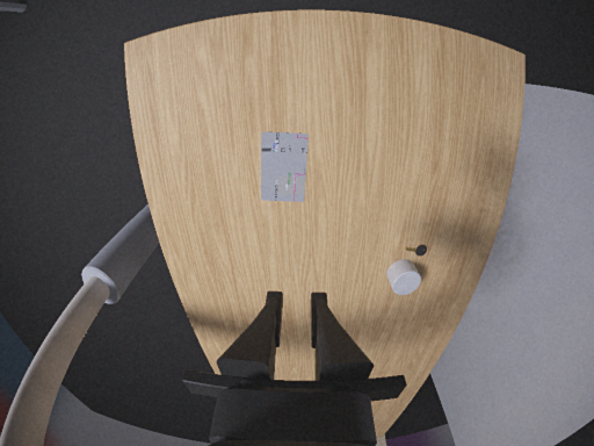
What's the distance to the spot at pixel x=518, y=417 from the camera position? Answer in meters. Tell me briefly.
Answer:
About 0.454 m from the camera.
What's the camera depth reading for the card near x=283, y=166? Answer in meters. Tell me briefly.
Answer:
0.307 m, roughly.
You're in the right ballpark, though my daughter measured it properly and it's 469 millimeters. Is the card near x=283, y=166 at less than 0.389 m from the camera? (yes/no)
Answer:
no
